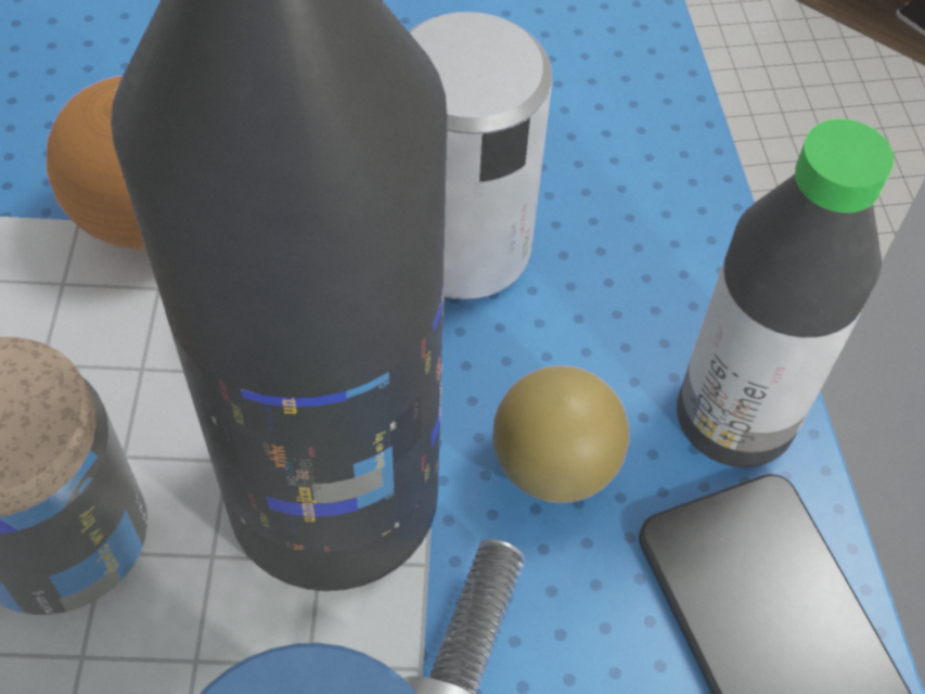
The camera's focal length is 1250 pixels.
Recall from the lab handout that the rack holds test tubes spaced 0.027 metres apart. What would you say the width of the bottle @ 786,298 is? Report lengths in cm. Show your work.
Depth ≈ 46.2 cm
Edges: (724, 259), (853, 324)
Apparent span = √((853 − 724)² + (324 − 259)²) = 144 px
Actual span = depth × apparent span ÷ focal length = 46.2 × 144 ÷ 1250 = 5.3 cm
